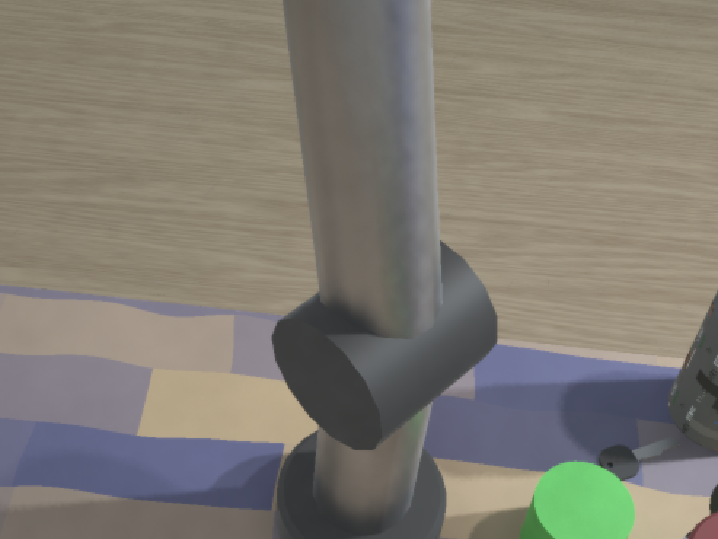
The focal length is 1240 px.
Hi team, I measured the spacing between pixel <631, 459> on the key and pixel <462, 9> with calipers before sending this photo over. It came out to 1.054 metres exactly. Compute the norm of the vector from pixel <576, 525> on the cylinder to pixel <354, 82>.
It comes to 0.256 metres.

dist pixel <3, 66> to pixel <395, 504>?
1.066 metres

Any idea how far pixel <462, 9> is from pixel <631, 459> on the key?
Straight line: 1.054 metres.

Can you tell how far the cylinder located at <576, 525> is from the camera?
0.536 metres from the camera.

